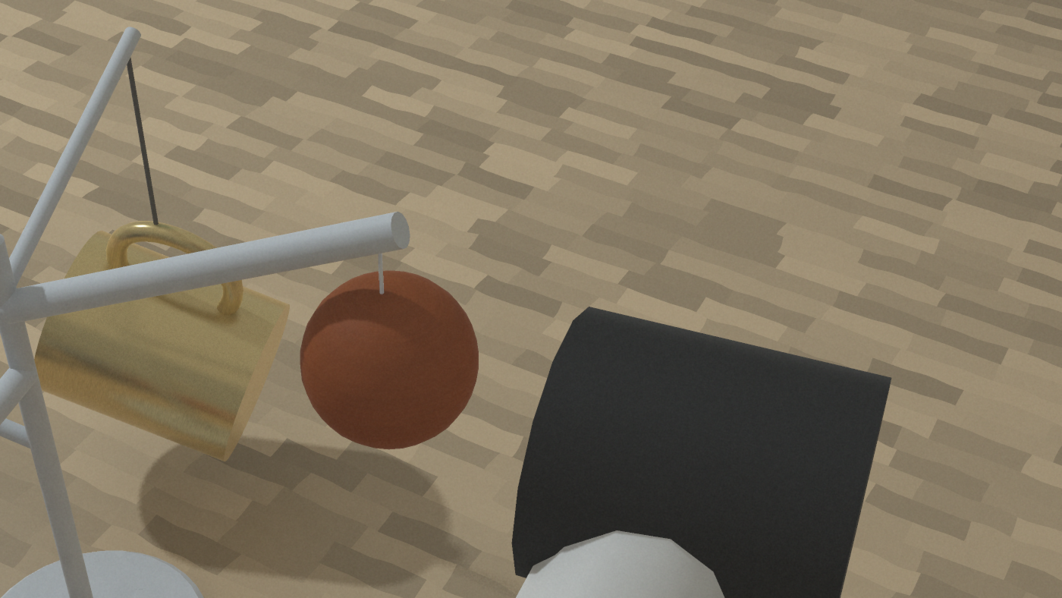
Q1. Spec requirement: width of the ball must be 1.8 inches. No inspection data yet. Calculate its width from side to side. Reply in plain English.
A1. Looks like 2.5 inches.

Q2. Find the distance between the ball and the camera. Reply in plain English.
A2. About 22 inches.

